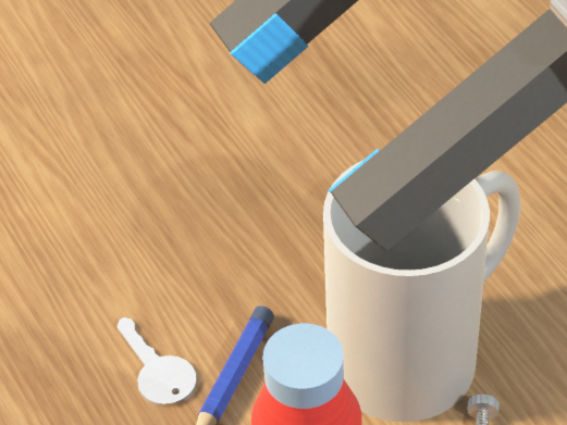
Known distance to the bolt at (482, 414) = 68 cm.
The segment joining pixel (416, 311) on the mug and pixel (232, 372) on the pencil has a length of 11.1 cm.
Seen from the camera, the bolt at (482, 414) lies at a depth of 68 cm.
